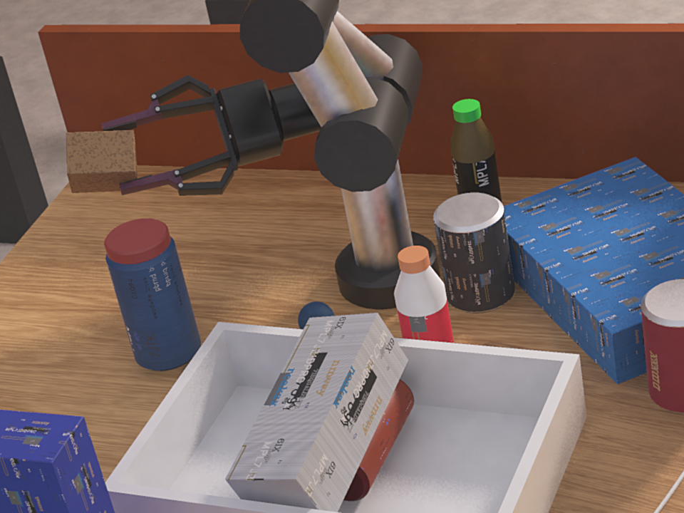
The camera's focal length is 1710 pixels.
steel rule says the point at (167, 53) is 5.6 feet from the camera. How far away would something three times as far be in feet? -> 16.8 feet
